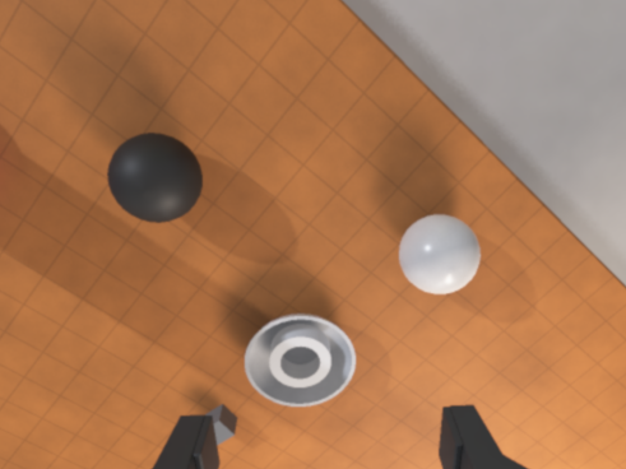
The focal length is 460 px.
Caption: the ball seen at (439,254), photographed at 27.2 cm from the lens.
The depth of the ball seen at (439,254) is 27.2 cm.
